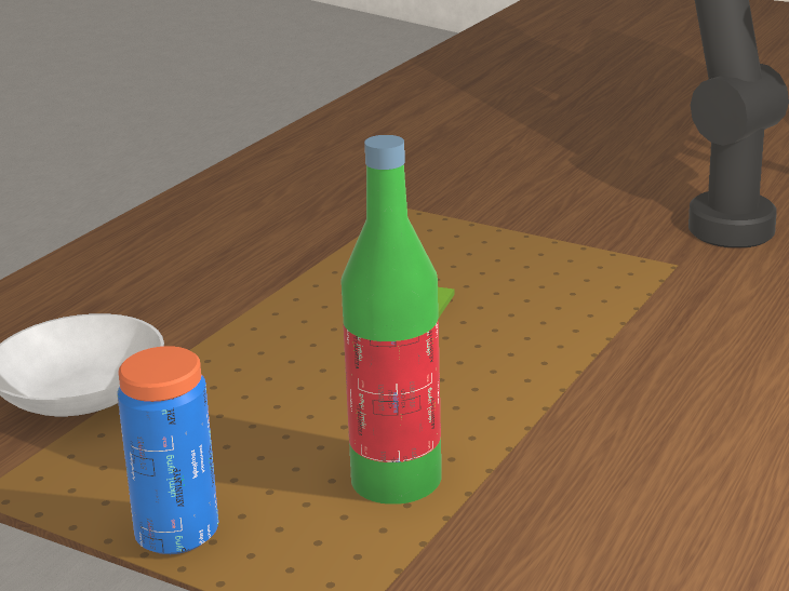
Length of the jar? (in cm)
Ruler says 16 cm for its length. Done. 16 cm
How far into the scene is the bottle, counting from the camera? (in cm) 103.5 cm
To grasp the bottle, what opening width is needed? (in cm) 7.6 cm
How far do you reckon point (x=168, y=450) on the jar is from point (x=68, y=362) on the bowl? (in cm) 34.4 cm
